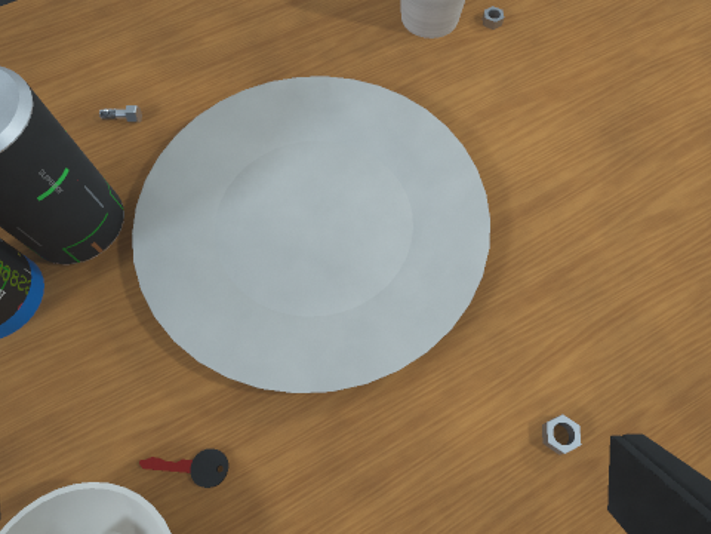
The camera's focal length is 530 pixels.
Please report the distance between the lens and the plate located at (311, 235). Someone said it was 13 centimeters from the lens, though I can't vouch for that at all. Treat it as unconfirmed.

It's roughly 36.9 centimeters from the lens.

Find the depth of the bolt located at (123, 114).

About 40.6 centimeters.

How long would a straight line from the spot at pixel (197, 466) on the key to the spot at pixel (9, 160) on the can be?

They're about 19.3 centimeters apart.

